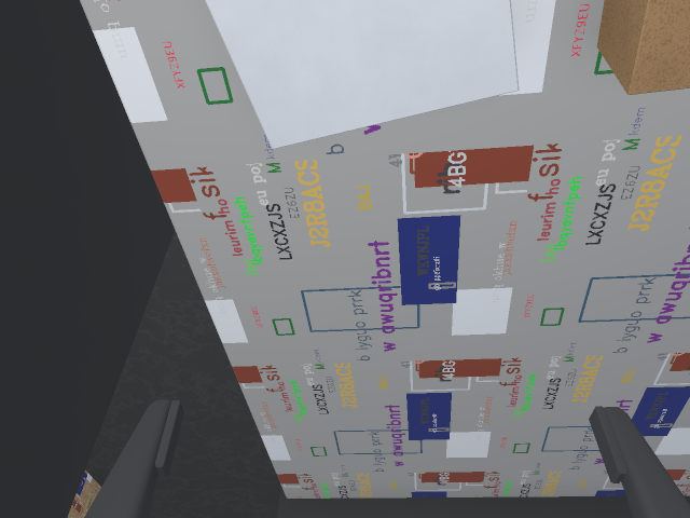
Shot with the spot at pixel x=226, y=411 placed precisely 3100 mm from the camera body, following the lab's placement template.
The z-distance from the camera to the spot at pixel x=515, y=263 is 613 mm.
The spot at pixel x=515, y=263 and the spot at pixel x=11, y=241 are 850 mm apart.
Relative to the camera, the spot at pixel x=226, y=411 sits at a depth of 3100 mm.
